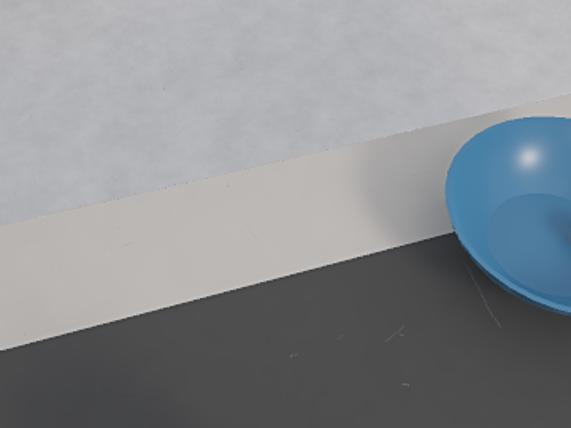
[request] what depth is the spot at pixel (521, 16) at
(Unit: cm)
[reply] It's about 160.8 centimetres away.
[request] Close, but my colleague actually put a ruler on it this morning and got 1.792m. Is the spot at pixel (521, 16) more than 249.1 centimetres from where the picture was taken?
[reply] no
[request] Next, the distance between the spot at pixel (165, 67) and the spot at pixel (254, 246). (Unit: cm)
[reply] It comes to 127.3 centimetres.
